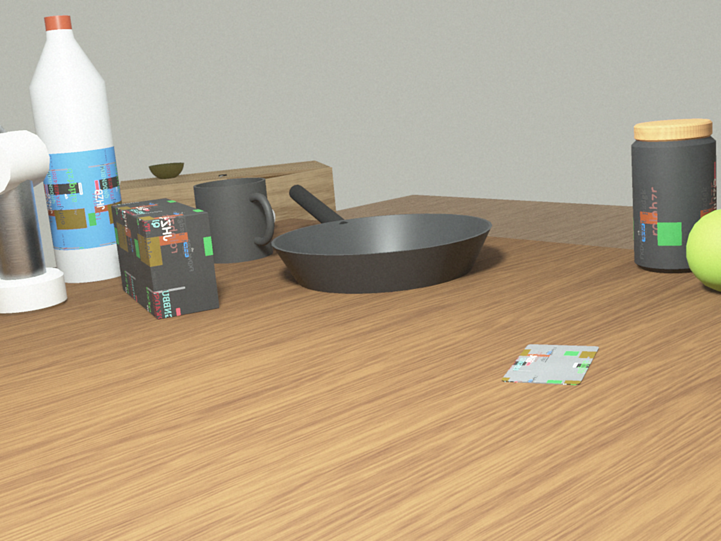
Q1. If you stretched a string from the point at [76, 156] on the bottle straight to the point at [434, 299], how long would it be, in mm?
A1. The distance is about 478mm.

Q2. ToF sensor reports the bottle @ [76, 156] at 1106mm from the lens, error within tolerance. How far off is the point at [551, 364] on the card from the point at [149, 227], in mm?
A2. It comes to 418mm.

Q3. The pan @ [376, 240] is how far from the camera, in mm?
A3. The depth is 1136mm.

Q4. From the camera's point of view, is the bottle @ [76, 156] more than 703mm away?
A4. Yes

